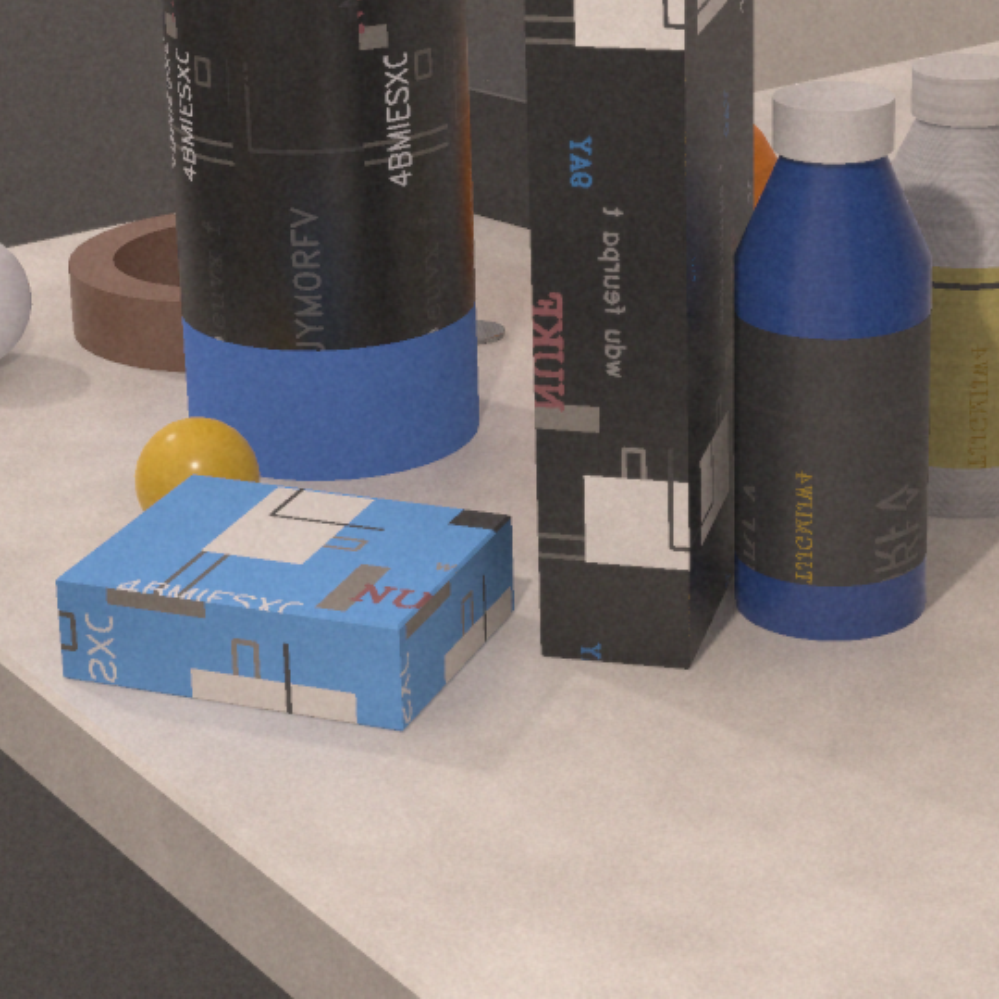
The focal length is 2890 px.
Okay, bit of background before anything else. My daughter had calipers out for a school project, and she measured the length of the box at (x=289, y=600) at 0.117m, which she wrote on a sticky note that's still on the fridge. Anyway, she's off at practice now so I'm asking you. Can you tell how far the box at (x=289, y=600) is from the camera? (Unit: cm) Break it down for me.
True size ≈ 11.7 cm (given)
Endpoints: (64, 573), (495, 628)
Size in the image = √((495 − 64)² + (628 − 573)²) = 434 px
Distance from the camera = focal length × true size ÷ size in the image = 2890 × 11.7 ÷ 434 = 77.9 cm
